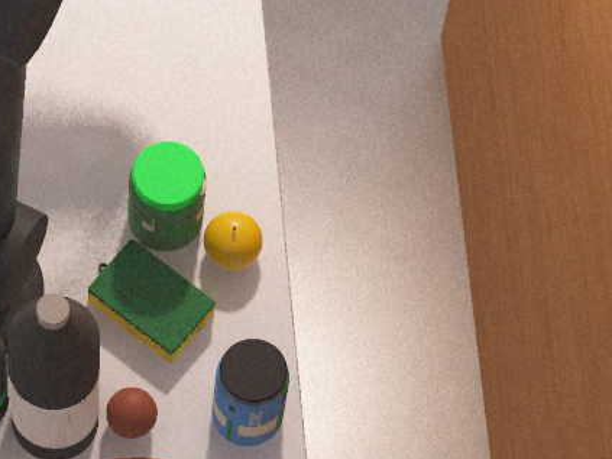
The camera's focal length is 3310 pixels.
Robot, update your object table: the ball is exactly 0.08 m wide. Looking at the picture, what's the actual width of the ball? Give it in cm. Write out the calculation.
True span ~ 8.0 cm (given)
Answer: 8.0 cm
